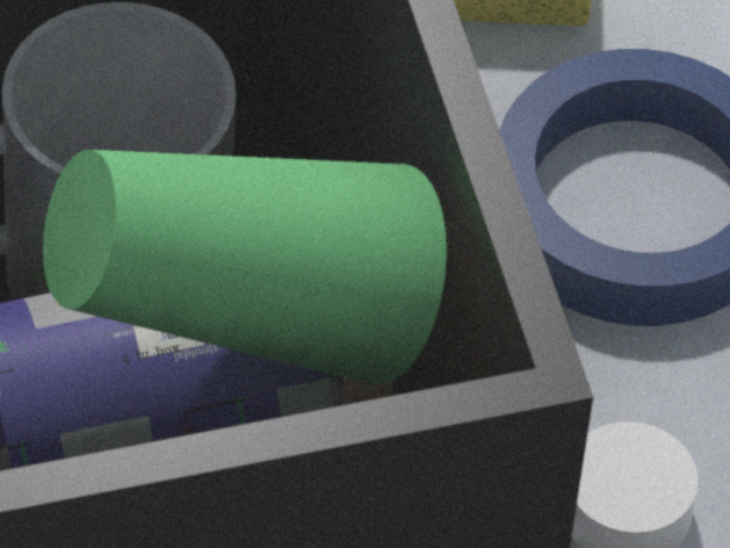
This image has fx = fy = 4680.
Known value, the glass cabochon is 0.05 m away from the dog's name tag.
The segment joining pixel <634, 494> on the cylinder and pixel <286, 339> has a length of 0.21 m.
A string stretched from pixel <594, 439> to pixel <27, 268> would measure 0.2 m.
